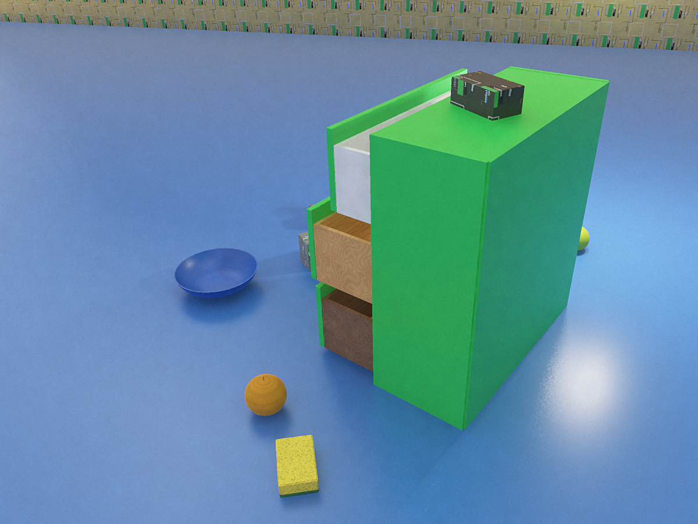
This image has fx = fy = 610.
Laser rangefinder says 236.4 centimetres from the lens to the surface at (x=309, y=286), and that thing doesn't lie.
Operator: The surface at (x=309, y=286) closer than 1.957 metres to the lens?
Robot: no
